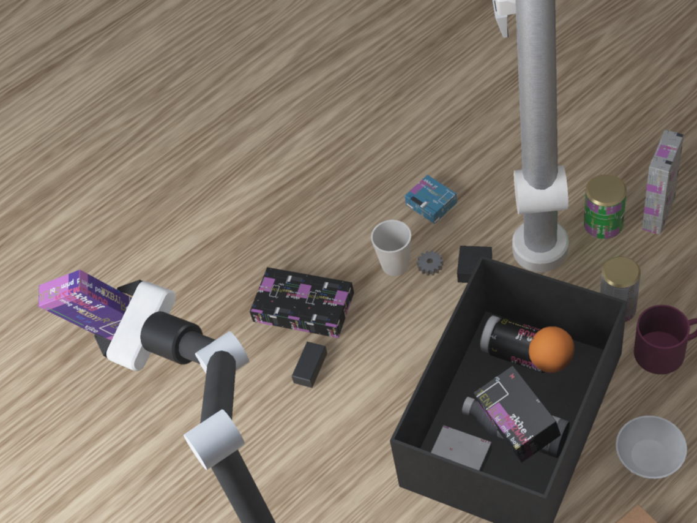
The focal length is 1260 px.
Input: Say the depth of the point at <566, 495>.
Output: 2.08m
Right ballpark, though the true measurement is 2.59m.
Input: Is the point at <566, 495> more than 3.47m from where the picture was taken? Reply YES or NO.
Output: NO
